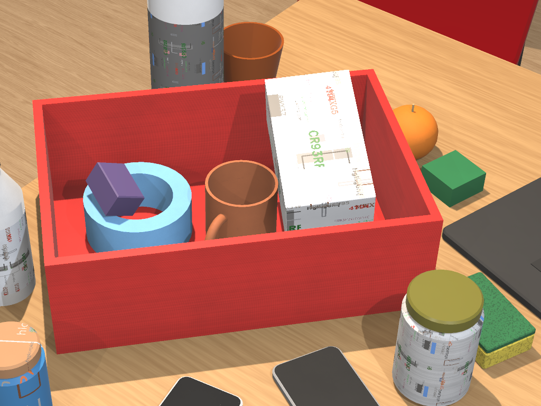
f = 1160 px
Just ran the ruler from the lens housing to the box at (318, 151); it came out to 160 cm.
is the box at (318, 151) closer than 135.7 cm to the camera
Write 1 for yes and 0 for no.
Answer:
0
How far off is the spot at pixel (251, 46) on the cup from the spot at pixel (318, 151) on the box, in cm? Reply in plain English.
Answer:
In the real scene, the spot at pixel (318, 151) on the box and the spot at pixel (251, 46) on the cup are separated by 49.8 cm, point to point.
